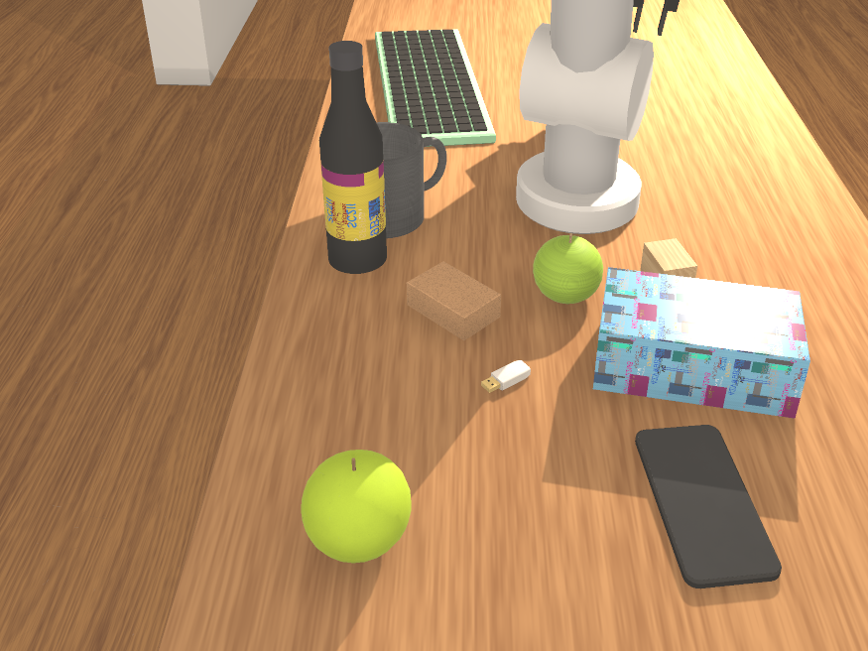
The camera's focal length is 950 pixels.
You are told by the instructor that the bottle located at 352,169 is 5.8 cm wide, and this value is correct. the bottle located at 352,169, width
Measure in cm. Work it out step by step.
Real size = 5.8 cm (from the question)
There's nothing to calculate: the width is 5.8 cm.
